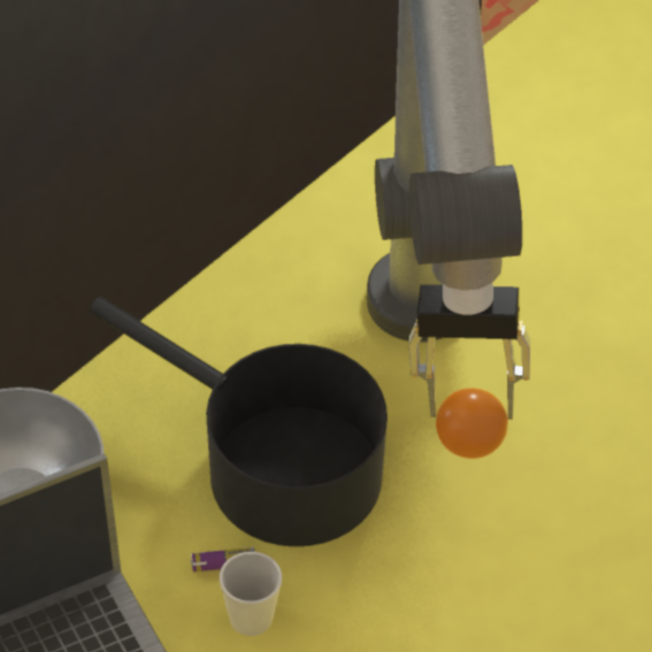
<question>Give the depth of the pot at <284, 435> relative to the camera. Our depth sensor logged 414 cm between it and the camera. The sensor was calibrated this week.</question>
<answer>The answer is 414 cm.</answer>
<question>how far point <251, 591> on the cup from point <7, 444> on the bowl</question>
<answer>It comes to 34 cm.</answer>
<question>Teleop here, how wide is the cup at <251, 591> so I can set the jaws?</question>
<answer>6 cm</answer>
